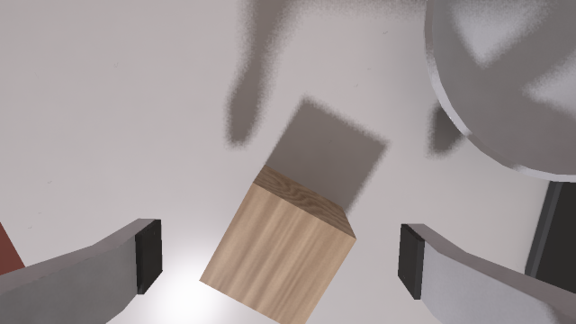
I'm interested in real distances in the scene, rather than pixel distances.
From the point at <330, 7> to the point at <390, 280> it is 15.7 cm.
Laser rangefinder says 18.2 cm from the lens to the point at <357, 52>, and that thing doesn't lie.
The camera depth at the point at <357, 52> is 18.2 cm.
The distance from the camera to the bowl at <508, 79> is 17.8 cm.
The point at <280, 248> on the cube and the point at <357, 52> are 11 cm apart.
